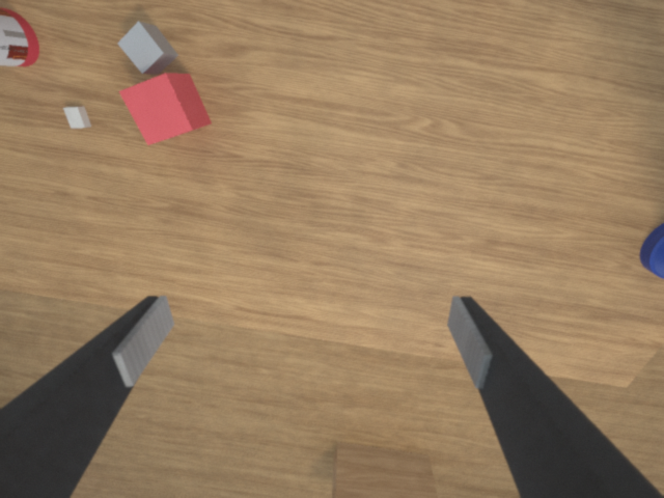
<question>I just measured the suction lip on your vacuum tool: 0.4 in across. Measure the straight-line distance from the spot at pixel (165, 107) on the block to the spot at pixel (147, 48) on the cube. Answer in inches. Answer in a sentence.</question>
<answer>Measured point to point, the spot at pixel (165, 107) on the block and the spot at pixel (147, 48) on the cube are 2.4 in apart.</answer>
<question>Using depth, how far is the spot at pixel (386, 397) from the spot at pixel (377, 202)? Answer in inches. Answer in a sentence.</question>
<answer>From the spot at pixel (386, 397) to the spot at pixel (377, 202) it is 64.7 in.</answer>
